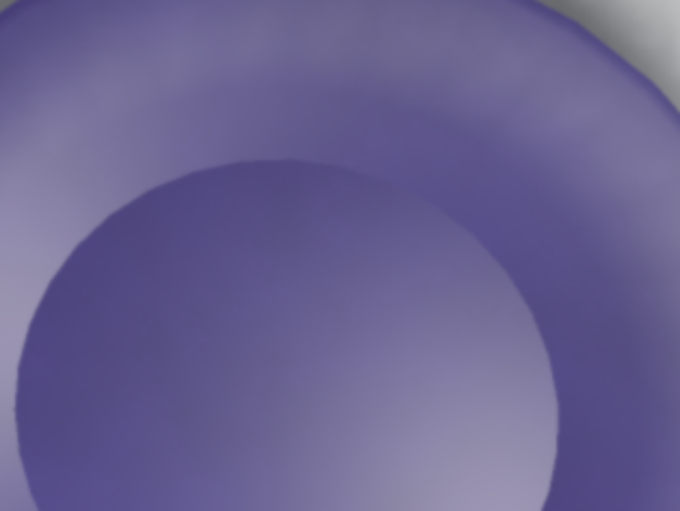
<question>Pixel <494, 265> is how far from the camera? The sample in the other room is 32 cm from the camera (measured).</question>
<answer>Roughly 22.3 cm.</answer>
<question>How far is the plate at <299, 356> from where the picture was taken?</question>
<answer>22.9 cm or so.</answer>
